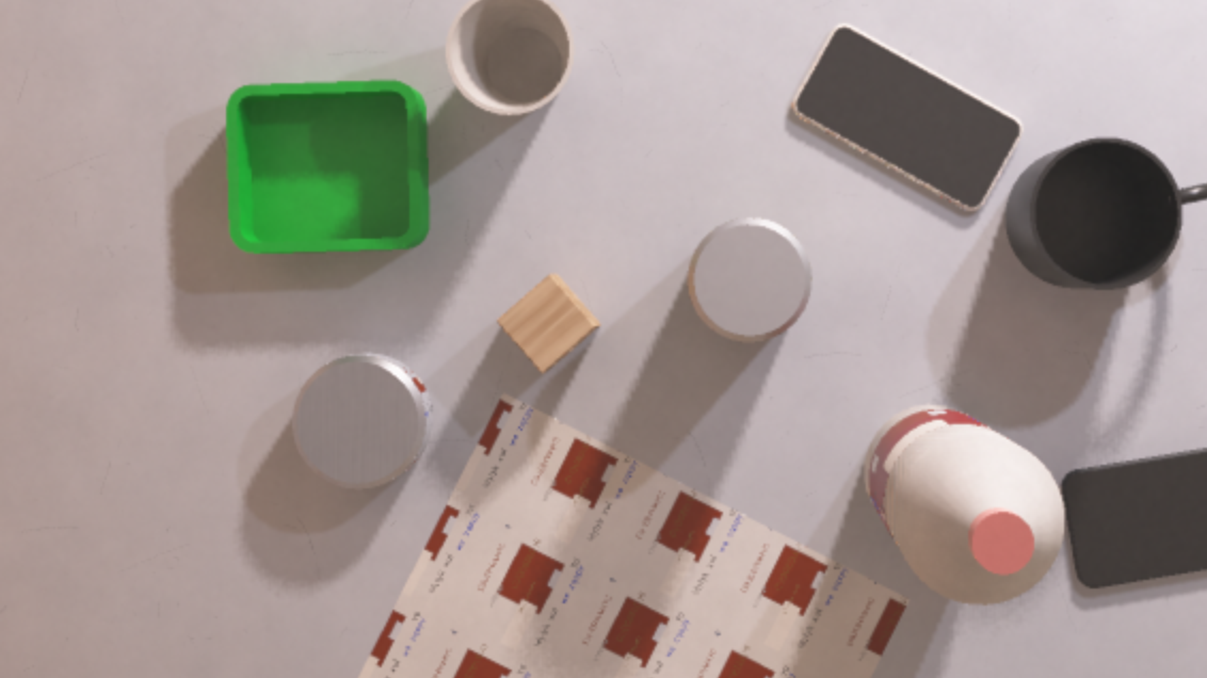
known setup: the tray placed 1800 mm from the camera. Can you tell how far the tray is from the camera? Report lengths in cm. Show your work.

Distance from the camera ~ 180.0 cm (as stated)
Answer: 180.0 cm
